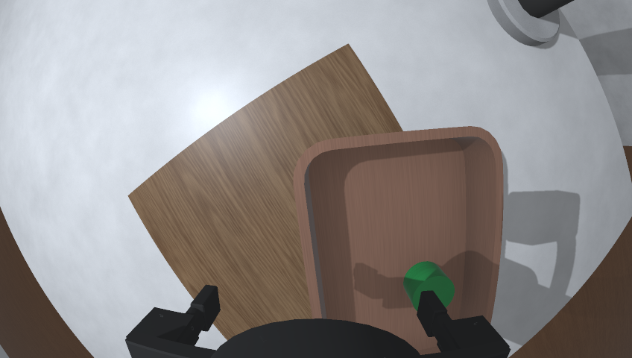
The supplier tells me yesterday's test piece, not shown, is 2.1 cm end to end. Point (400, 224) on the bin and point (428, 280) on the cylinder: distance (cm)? 5.3
